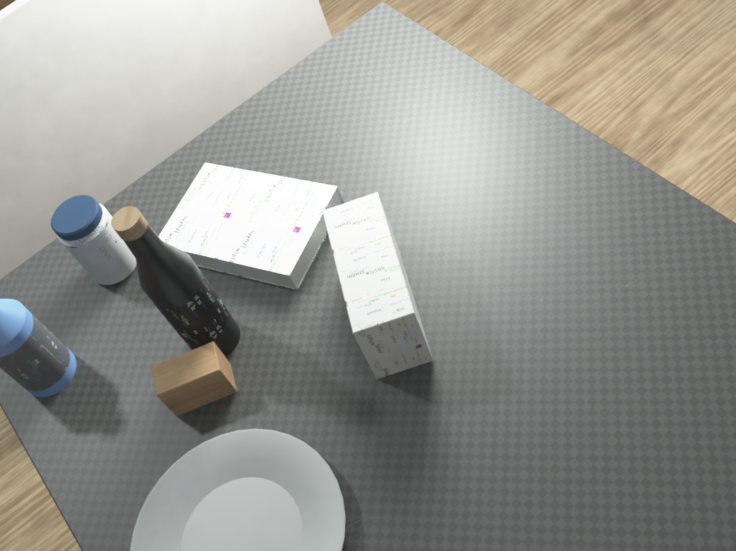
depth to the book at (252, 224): 43.4 in
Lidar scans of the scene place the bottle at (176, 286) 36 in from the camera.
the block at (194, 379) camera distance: 37.5 in
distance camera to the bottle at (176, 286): 36 in
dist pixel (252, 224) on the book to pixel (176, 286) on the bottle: 7.7 in
